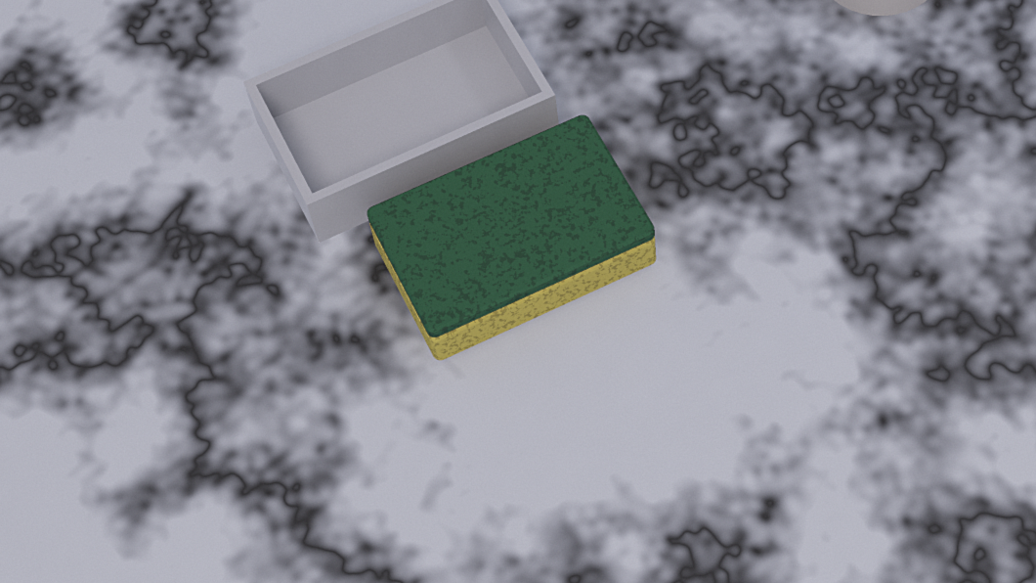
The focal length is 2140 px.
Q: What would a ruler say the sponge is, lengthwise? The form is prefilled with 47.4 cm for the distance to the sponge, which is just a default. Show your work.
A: Distance from the camera ~ 76.0 cm
Endpoints: (398, 287), (626, 183)
Apparent size = sqrt((626 - 398)**2 + (287 - 183)**2) = 251 px
True size = distance from the camera * apparent size / focal length = 76.0 * 251 / 2140 = 8.9 cm
